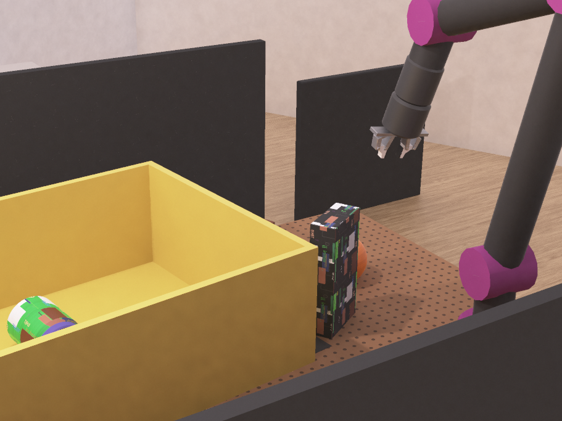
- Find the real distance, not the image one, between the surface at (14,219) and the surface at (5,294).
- 114 mm
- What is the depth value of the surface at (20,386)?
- 1027 mm
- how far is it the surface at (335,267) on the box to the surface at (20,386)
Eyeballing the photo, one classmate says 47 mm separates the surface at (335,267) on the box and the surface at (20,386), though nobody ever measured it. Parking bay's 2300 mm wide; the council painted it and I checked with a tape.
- 470 mm
